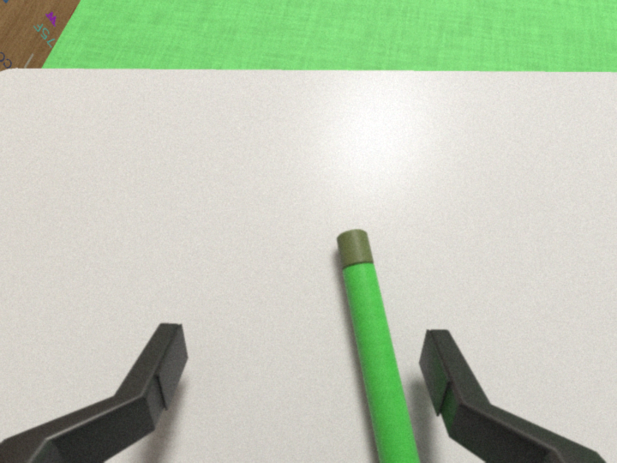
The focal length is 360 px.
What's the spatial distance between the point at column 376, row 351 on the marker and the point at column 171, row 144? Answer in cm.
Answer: 12.8 centimetres.
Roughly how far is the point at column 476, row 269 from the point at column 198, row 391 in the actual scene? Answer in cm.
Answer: 11.7 centimetres.
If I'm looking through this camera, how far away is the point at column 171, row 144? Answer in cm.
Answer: 16.7 centimetres.
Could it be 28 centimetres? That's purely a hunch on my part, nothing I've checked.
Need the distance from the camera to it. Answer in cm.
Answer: 16.7 centimetres.
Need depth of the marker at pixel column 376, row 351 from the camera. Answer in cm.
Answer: 12.2 centimetres.
